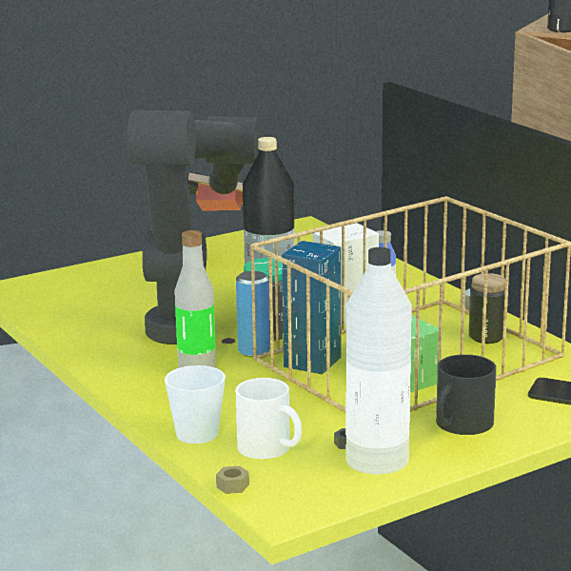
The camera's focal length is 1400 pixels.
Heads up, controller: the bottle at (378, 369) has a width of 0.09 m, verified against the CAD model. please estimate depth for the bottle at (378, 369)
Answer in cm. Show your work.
Real span ≈ 9.0 cm (as stated)
Endpoints: (346, 360), (410, 360)
Span in the image = 410 − 346 = 64 px
Distance = focal length × real span / span in the image = 1400 × 9.0 / 64 = 196.9 cm
